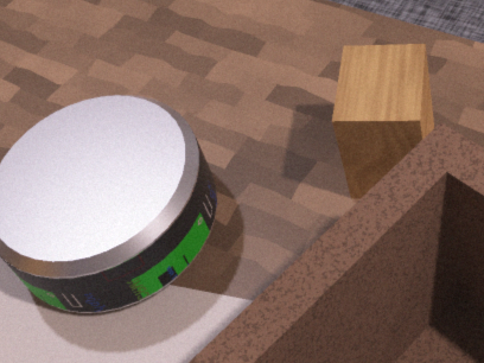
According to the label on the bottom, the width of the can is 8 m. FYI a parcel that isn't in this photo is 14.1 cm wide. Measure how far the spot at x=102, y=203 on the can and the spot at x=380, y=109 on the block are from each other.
10.7 cm
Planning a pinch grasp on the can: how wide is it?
About 8 cm, going by the photo. Is 8 m a typo?
